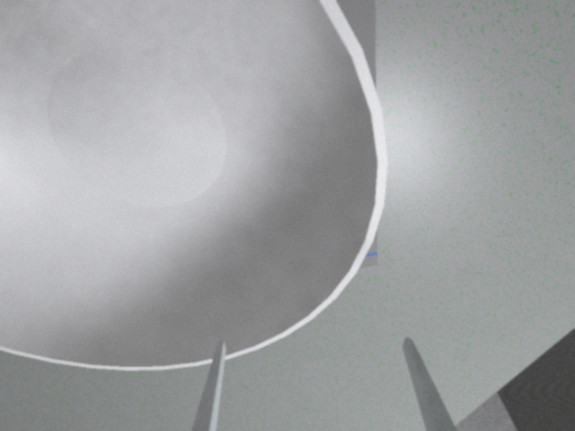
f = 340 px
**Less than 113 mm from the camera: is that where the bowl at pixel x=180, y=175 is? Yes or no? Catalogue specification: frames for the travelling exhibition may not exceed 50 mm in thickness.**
no

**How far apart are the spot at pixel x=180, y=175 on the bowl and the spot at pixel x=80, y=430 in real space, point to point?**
Estimated: 352 mm.

